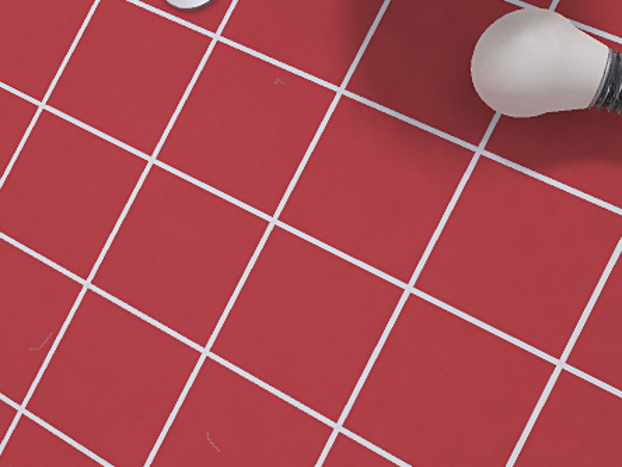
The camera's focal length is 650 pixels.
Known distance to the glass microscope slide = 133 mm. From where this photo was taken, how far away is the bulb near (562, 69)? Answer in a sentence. The camera is 180 mm from the bulb near (562, 69).
